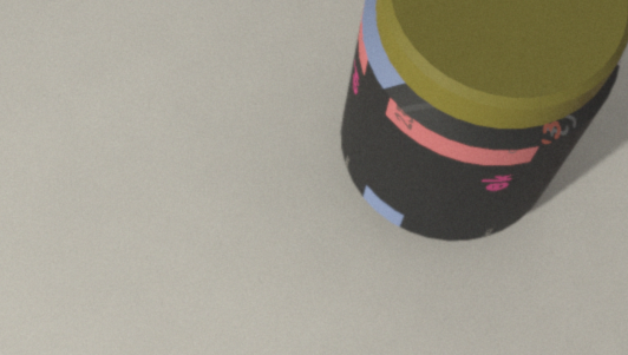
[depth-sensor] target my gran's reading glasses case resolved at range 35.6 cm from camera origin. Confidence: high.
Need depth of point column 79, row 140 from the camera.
It's roughly 34.8 cm from the lens.
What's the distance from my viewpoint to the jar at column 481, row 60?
It's 25.8 cm away.
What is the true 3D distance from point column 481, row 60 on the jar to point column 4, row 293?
Straight line: 16.2 cm.
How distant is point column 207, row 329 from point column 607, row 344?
About 12.2 cm apart.
